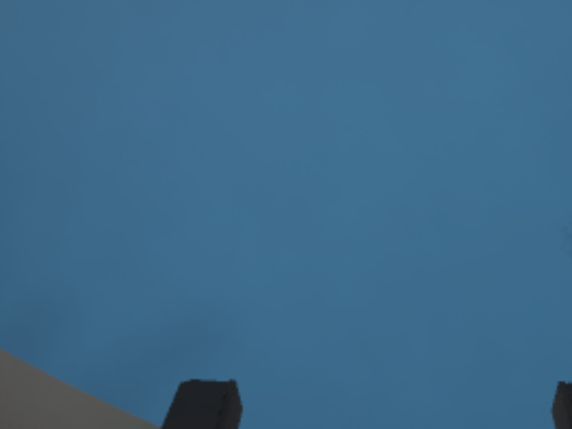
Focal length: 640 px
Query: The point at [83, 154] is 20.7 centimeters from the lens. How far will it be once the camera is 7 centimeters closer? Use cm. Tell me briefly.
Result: That comes to 13.7 centimeters.
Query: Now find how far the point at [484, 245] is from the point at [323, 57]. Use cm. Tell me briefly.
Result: The Euclidean distance from the point at [323, 57] to the point at [484, 245] measures 8.1 centimeters.
